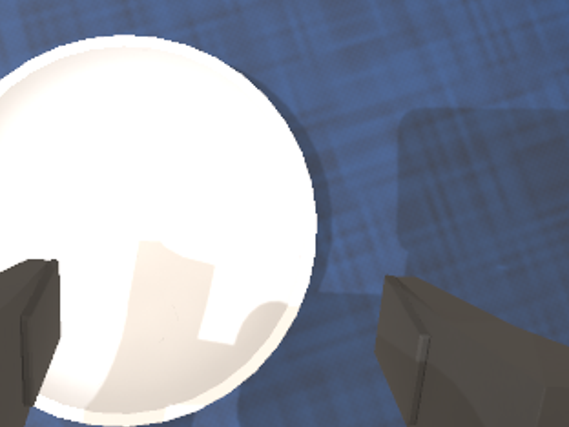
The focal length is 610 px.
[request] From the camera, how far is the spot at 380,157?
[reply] 19.7 cm
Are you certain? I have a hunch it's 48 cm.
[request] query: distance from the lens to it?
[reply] 19.7 cm
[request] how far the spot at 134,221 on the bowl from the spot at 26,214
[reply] 3.1 cm
